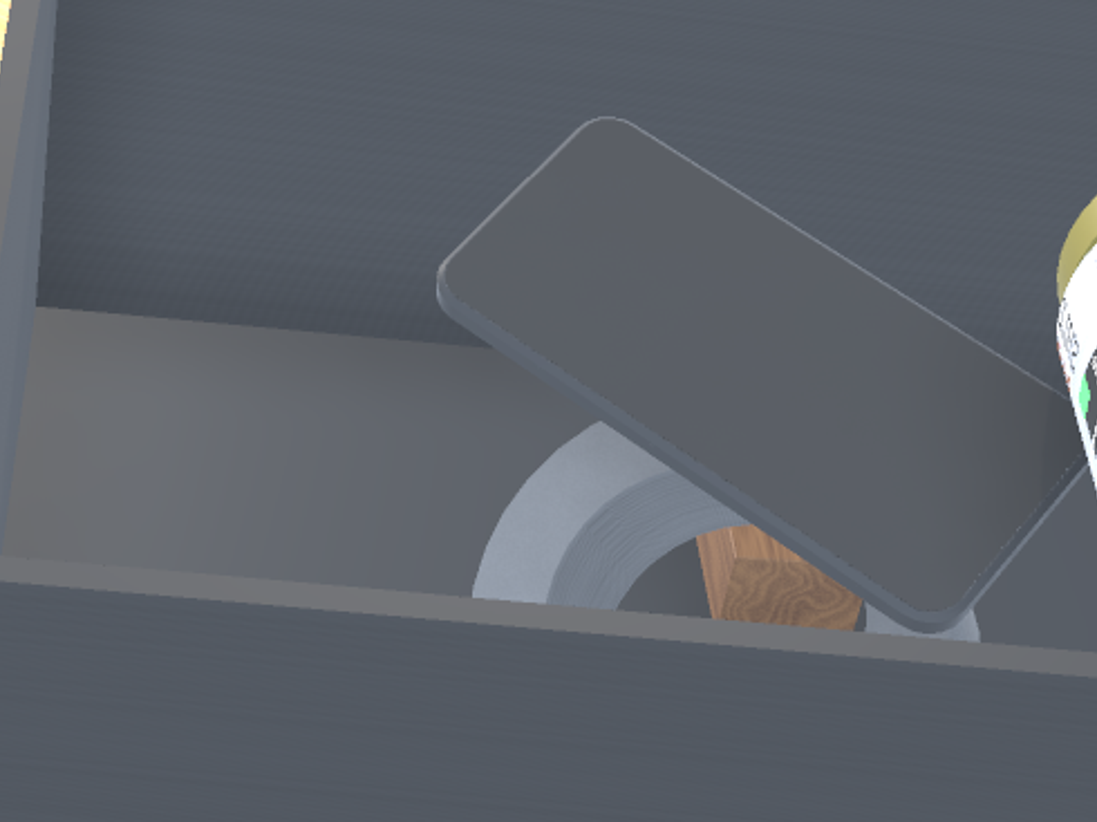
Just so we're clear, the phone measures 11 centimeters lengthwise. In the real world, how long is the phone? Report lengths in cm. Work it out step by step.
Real span ~ 11.0 cm (given)
So the length is 11.0 cm.
